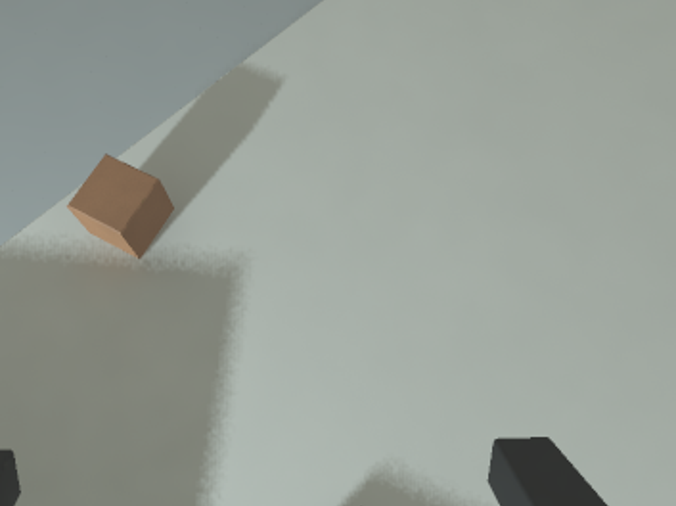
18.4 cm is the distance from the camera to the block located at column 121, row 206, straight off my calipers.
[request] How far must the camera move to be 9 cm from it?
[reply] 9.4 cm
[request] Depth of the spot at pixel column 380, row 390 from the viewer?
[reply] 18.7 cm
